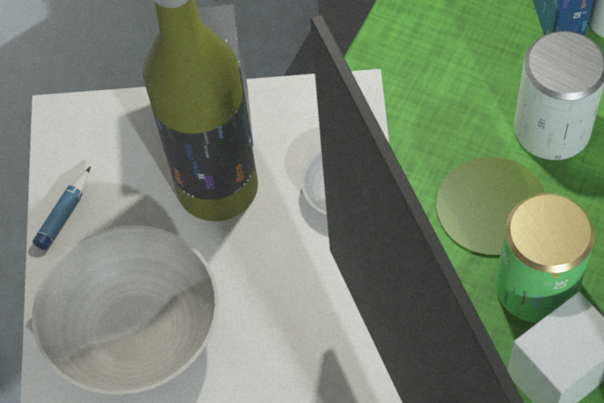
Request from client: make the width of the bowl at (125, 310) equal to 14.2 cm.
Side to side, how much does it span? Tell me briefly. That'd be about 15.4 cm.
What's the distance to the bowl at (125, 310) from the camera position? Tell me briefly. Estimated at 112.4 cm.
